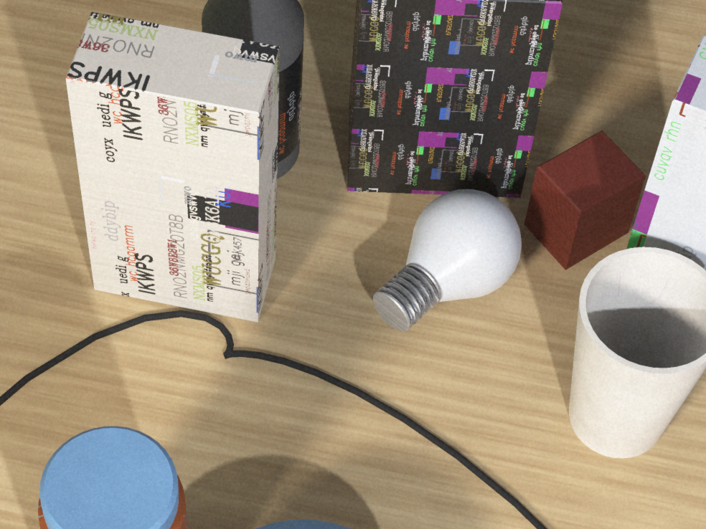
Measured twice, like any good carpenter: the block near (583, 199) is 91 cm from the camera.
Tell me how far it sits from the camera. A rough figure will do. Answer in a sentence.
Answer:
The depth is 91 cm.
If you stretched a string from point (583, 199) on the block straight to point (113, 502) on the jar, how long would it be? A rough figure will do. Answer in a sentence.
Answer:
It comes to 31 cm.
